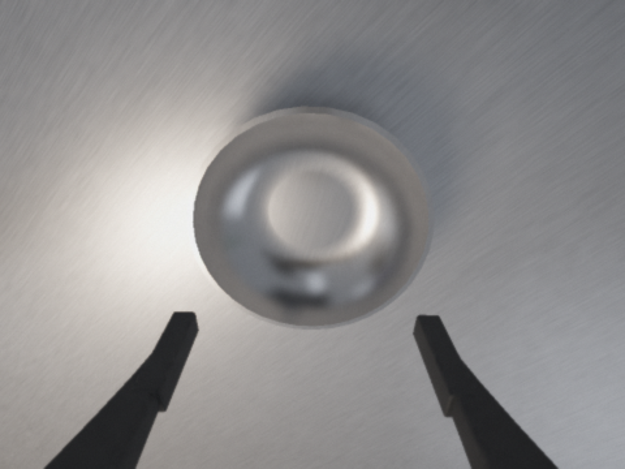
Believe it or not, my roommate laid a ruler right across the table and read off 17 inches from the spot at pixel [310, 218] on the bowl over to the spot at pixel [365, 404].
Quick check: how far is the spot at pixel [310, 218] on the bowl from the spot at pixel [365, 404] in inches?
17 inches
